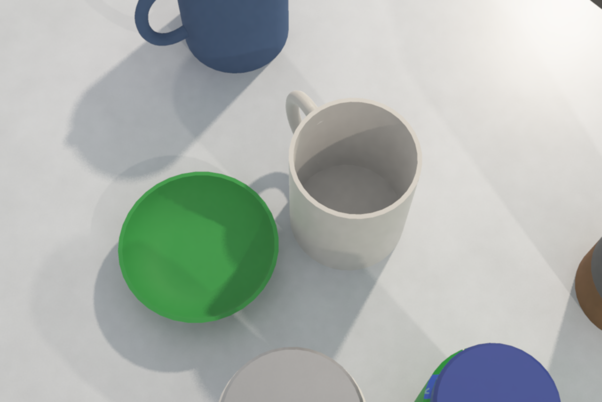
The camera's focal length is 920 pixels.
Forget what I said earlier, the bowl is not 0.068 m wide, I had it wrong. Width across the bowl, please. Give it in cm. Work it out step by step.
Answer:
Distance from the camera ≈ 64.7 cm
Edge pixels: (118, 247), (278, 247)
Span in pixels = 278 − 118 = 160 px
Real span = distance from the camera × span in pixels ÷ focal length = 64.7 × 160 ÷ 920 = 11.3 cm
